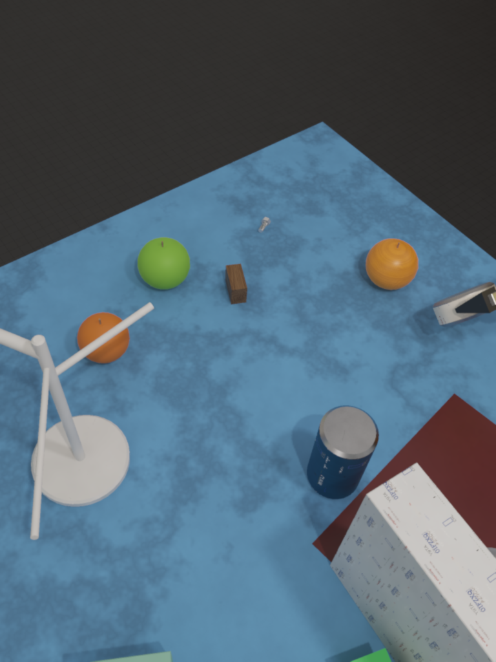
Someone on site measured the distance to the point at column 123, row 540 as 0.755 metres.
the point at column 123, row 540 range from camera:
0.755 metres.
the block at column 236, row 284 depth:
0.947 metres.
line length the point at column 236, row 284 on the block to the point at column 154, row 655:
0.505 metres.
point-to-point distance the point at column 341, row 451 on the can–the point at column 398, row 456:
0.165 metres.
